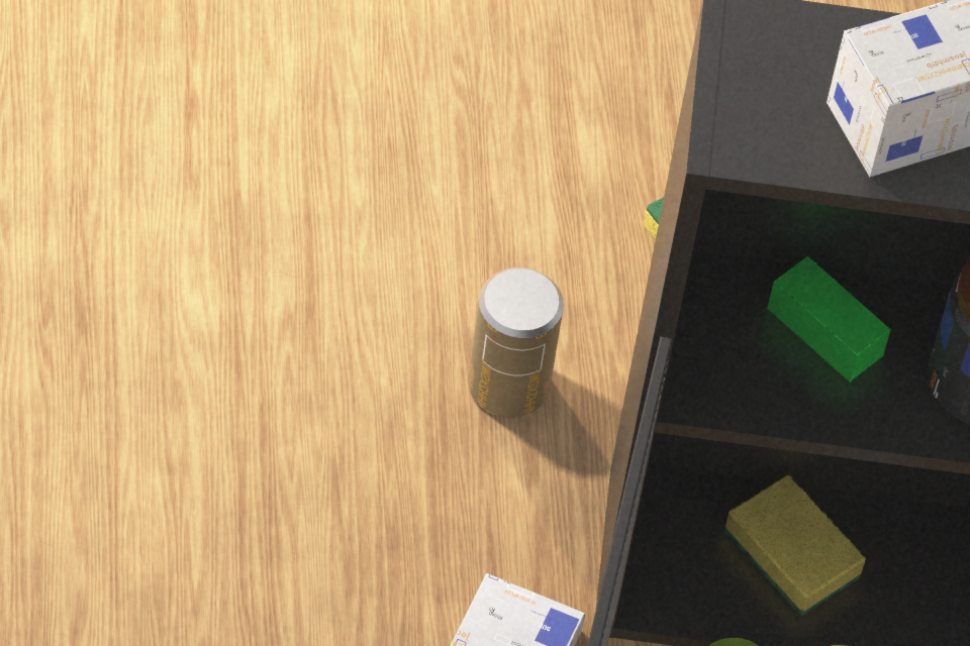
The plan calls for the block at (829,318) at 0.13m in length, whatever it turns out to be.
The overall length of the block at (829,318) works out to 0.09m.
